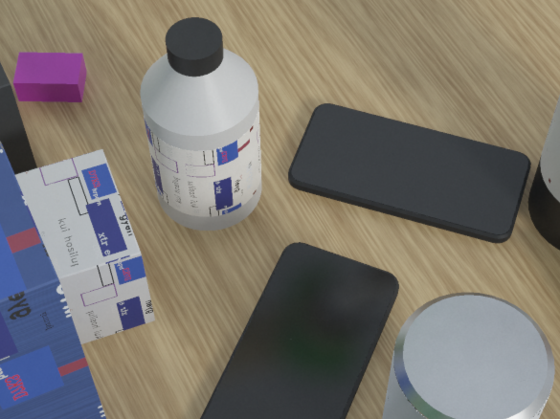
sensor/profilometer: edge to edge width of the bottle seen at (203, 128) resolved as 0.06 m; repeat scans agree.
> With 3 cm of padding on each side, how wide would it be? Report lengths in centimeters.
12 cm
